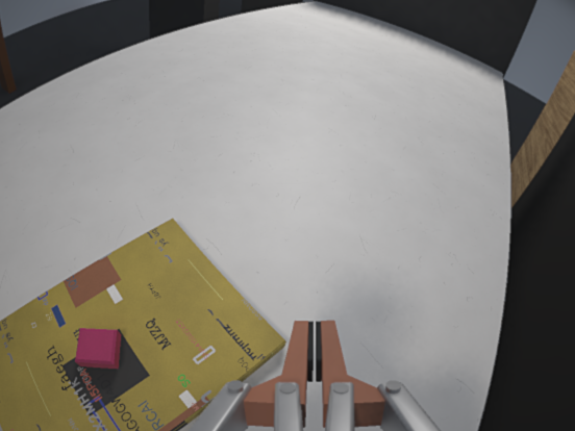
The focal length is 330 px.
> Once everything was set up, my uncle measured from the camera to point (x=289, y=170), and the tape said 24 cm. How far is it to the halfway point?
That comes to 12 cm.
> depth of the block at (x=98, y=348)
Along the camera's viewing axis, the block at (x=98, y=348) is 12 cm out.
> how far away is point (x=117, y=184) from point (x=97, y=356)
Between point (x=97, y=356) and point (x=117, y=184), the distance is 12.7 cm.
